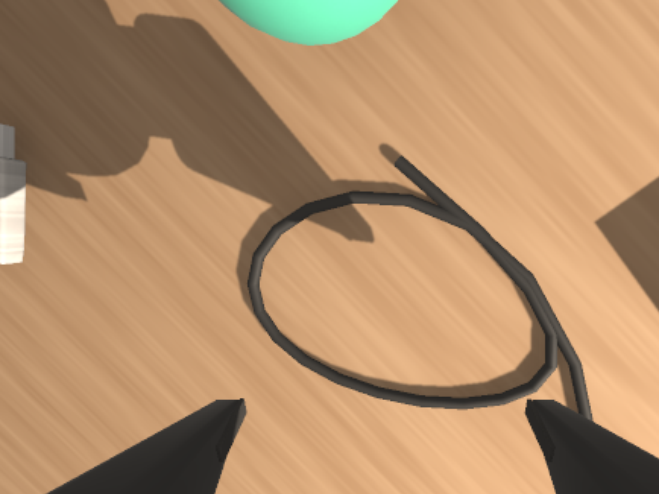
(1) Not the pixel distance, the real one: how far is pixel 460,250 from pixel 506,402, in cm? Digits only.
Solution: 5.8
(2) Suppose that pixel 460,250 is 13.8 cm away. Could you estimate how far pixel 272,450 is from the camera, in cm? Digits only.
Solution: 16.4
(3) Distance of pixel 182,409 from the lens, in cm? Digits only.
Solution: 17.4
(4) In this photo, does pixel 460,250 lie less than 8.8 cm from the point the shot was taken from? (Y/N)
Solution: N
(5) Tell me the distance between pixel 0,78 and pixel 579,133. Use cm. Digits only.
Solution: 21.3
